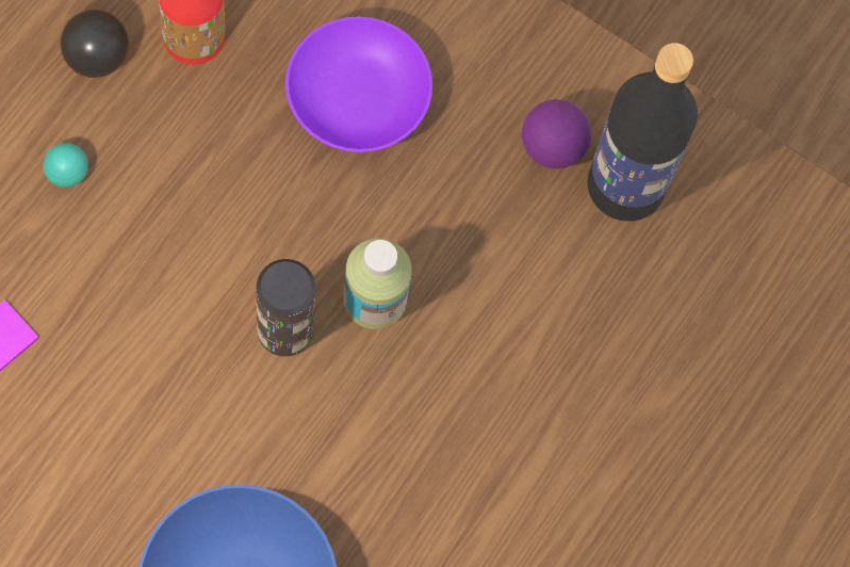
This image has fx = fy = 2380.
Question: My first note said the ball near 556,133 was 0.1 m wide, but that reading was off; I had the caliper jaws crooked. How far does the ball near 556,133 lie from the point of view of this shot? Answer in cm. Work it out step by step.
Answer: Real span ≈ 6.5 cm
Endpoints: (522, 134), (590, 134)
Span in pixels = 590 - 522 = 68 px
Distance = focal length × real span / span in pixels = 2380 × 6.5 / 68 = 227.5 cm
